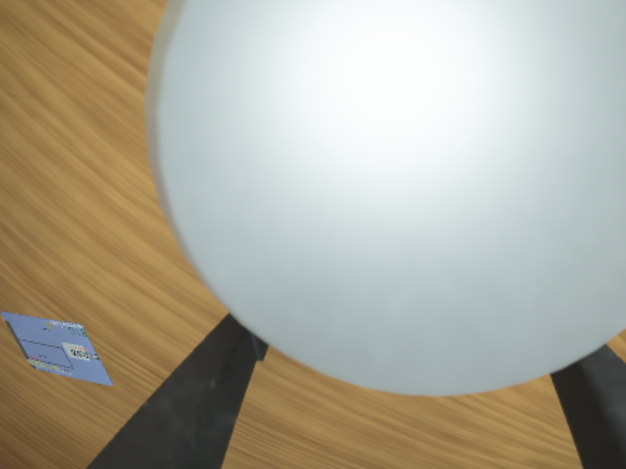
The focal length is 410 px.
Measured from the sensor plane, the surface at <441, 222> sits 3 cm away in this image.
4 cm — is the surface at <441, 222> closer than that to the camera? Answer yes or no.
Yes.
